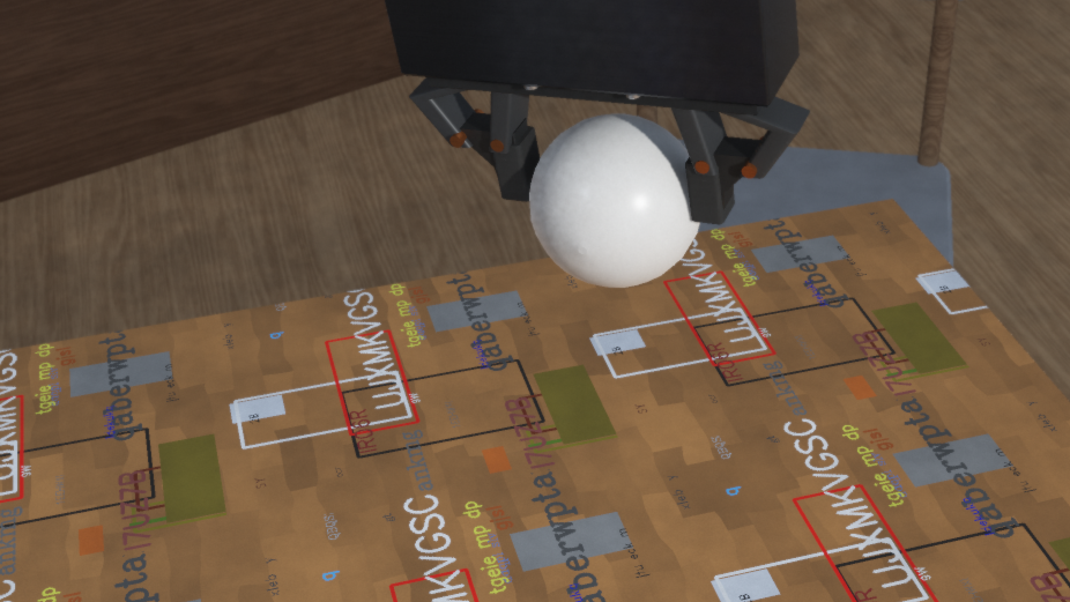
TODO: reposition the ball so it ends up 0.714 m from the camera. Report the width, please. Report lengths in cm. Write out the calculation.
Distance from the camera ≈ 51.0 cm
Opposite edges: (530, 214), (686, 189)
Apparent size = √((686 - 530)² + (214 - 189)²) = 158 px
Focal length ≈ 1610 px
Physical size = distance from the camera × apparent size / focal length = 51.0 × 158 / 1610 = 5.0 cm
